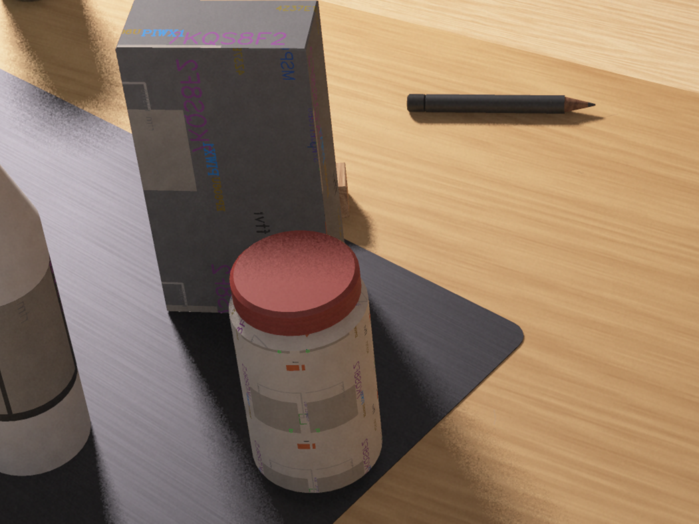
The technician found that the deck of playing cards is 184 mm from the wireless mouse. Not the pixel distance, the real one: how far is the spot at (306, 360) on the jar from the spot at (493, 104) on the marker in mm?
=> about 331 mm
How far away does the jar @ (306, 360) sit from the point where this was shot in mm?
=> about 838 mm
